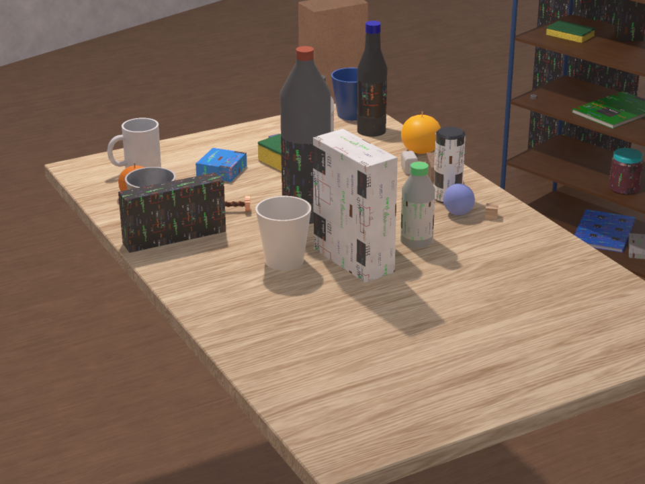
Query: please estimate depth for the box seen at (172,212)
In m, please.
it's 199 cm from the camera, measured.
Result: 1.99 m
